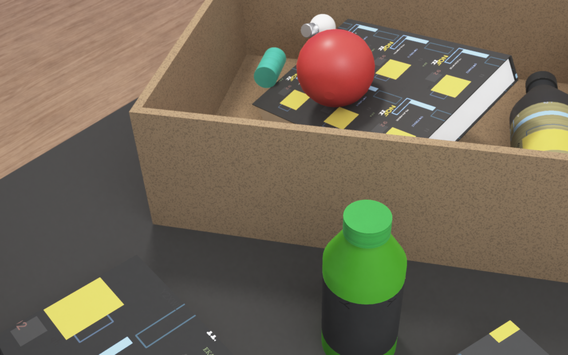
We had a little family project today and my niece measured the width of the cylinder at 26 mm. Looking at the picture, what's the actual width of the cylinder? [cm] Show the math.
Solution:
Real size = 2.6 cm, as given
No estimate is needed, so the answer is 2.6 cm.
